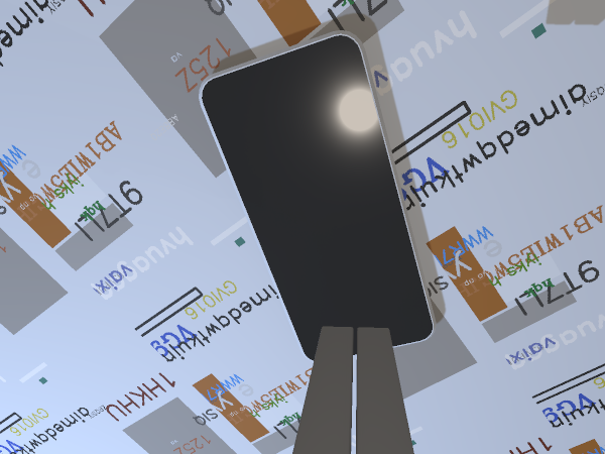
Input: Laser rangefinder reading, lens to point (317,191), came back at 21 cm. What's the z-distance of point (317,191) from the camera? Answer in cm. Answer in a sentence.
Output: The camera is 21 cm from point (317,191).
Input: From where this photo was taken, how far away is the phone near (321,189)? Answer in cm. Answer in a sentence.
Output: It's 20.9 cm away.
